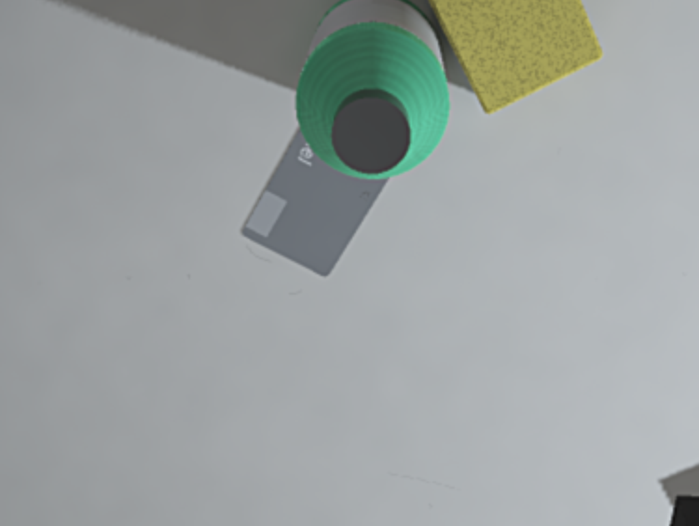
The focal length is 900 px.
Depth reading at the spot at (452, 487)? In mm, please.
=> 573 mm
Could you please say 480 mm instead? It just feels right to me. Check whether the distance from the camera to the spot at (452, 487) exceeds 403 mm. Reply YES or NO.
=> YES
